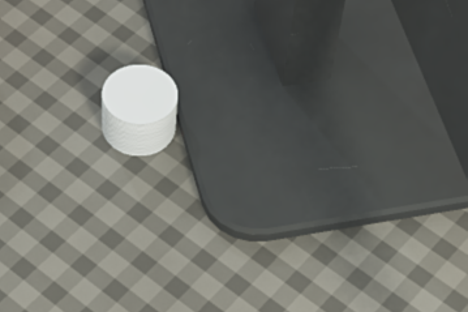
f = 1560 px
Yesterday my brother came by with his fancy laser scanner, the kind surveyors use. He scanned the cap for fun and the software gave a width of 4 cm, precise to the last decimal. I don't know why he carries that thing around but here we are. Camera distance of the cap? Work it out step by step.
Real span ≈ 4.0 cm (your figure)
Opposite edges: (102, 110), (175, 110)
Apparent span = 175 − 102 = 73 px
Distance from the camera = focal length × real span / apparent span = 1560 × 4.0 / 73 = 85.5 cm
